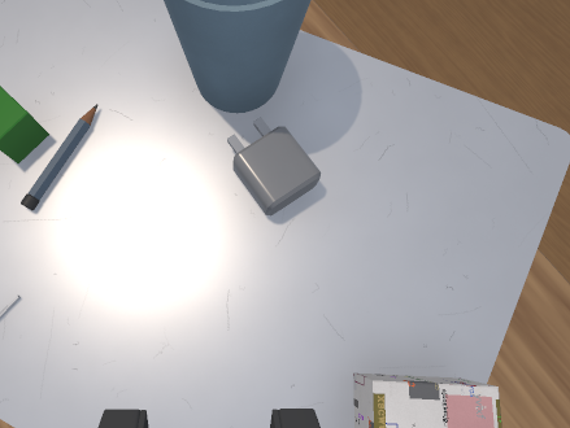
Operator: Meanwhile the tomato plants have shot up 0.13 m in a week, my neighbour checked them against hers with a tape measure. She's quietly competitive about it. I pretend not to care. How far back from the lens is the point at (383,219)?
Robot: 0.286 m
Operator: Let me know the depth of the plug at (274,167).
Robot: 0.261 m
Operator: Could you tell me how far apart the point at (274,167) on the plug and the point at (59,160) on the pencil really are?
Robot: 0.153 m
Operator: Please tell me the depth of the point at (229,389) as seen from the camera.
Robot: 0.241 m
